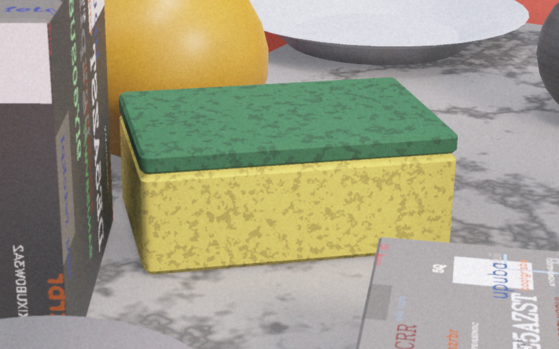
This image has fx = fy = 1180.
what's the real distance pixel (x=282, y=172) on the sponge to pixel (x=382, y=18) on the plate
~29.6cm
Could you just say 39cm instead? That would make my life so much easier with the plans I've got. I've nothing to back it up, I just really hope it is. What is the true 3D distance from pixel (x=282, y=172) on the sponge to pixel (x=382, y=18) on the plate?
~29.6cm
